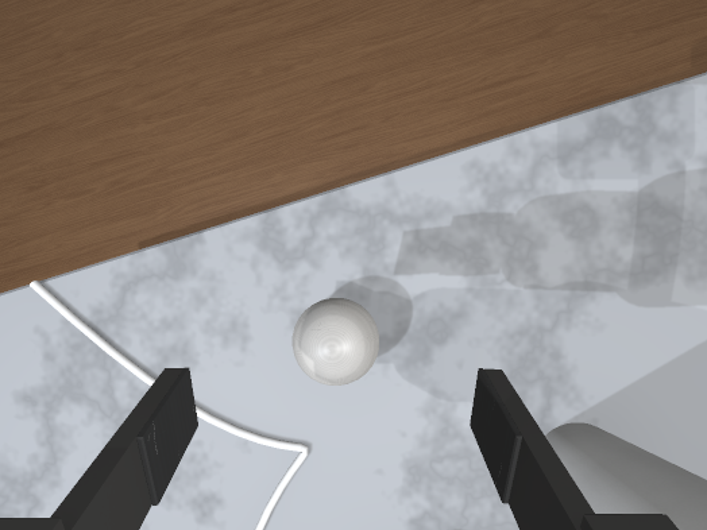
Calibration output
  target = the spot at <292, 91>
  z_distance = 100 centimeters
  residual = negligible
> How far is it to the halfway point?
50 centimeters
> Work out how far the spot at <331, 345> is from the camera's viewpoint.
~16.3 centimeters
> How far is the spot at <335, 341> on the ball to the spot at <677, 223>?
~18.1 centimeters
